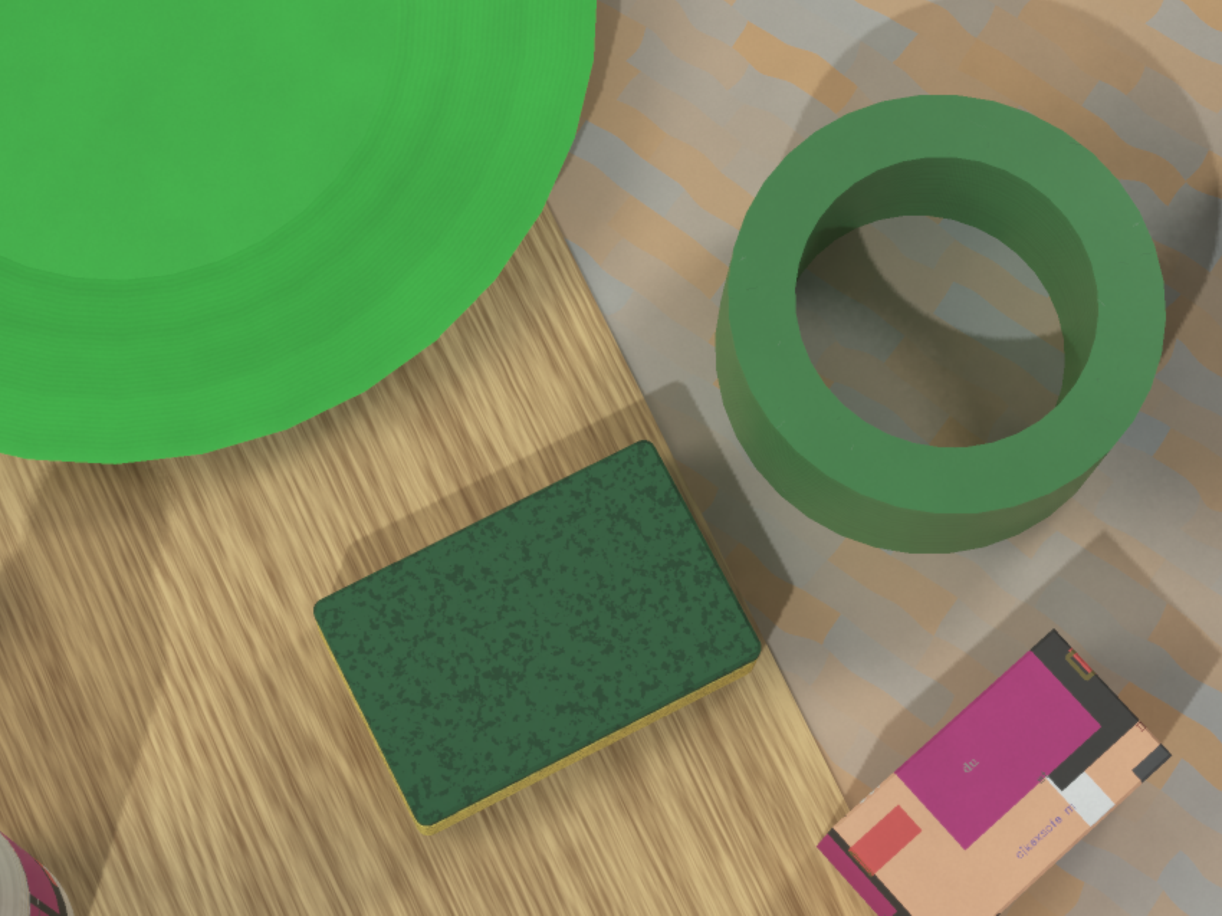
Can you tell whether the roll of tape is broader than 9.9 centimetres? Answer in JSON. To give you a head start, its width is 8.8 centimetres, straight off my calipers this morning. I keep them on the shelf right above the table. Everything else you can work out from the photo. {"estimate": false}
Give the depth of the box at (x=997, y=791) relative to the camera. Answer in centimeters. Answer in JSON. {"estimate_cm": 61.2}
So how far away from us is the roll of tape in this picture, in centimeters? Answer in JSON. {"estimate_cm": 65.7}
